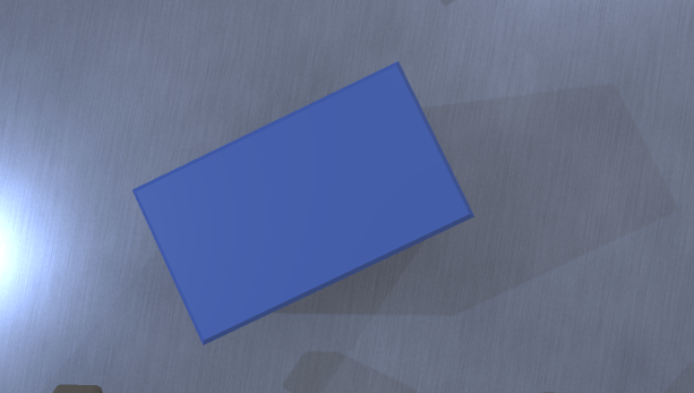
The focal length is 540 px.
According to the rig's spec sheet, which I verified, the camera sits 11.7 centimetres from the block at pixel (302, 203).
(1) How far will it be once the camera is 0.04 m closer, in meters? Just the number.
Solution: 0.077
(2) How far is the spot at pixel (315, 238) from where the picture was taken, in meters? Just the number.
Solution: 0.116
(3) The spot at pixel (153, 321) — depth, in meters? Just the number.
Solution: 0.165
